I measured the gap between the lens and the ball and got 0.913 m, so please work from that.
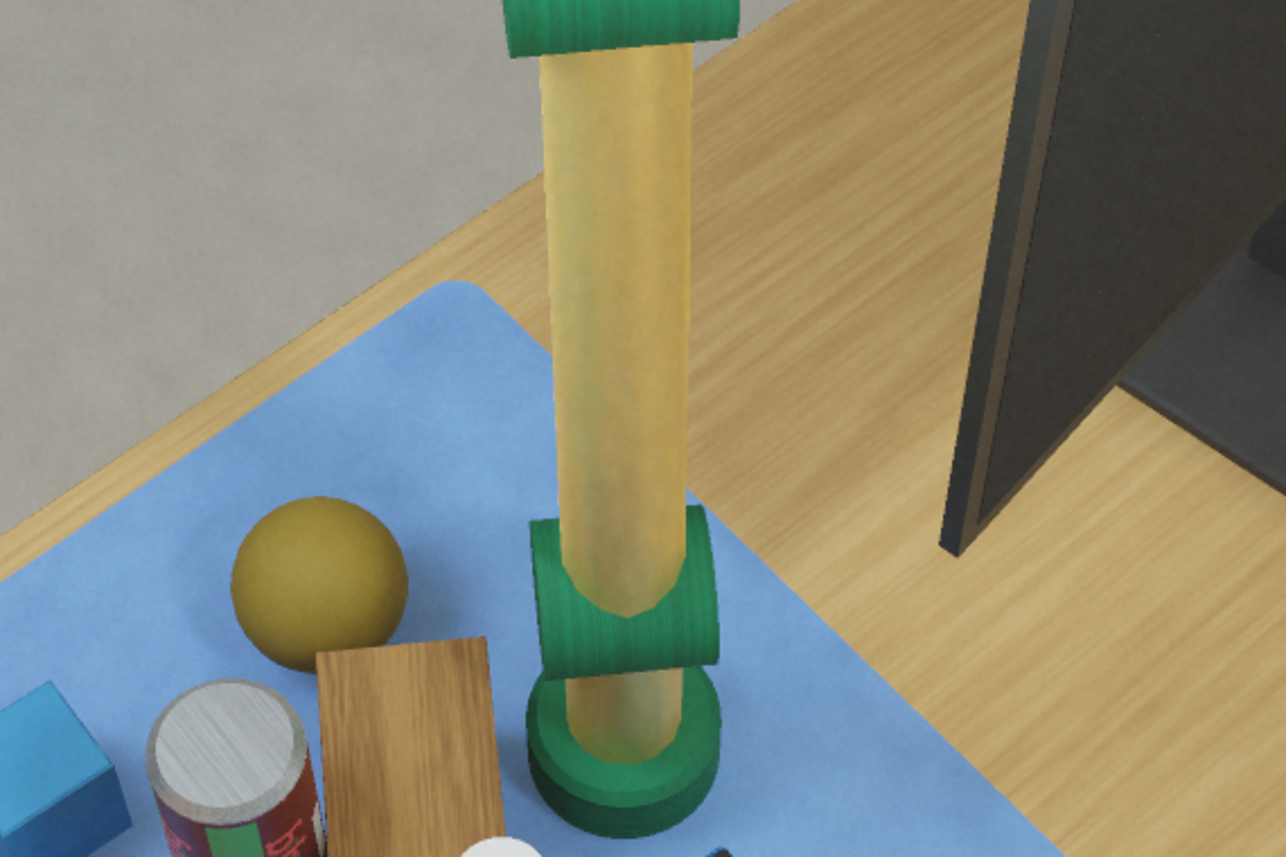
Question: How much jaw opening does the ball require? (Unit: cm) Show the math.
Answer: Distance ≈ 91.3 cm, as given
Edge pixels: (235, 615), (398, 547)
Apparent span = sqrt((398 - 235)^2 + (615 - 547)^2) = 177 px
Focal length ≈ 3010 px
True span = distance * apparent span / focal length = 91.3 * 177 / 3010 = 5.4 cm
